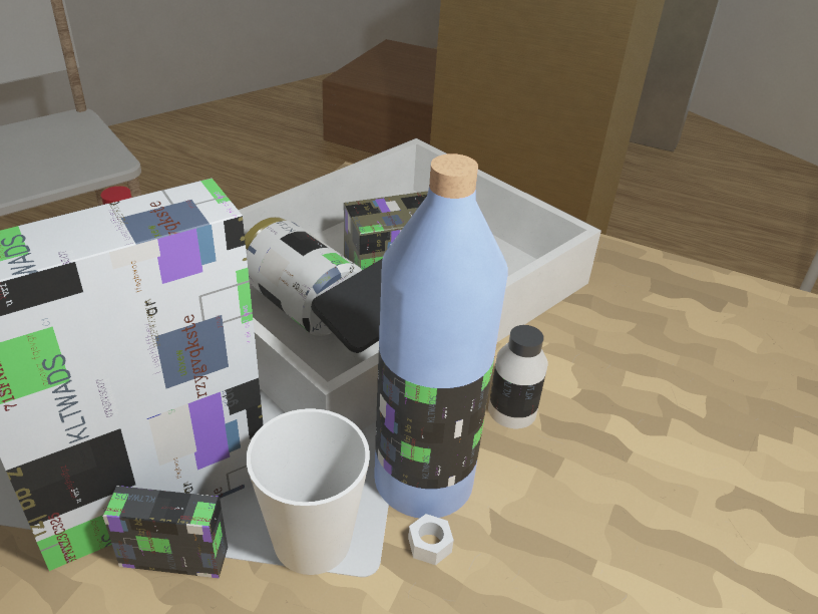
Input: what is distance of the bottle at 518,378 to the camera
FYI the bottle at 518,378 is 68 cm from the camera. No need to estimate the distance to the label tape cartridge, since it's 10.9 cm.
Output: From what you told me, 68 cm.
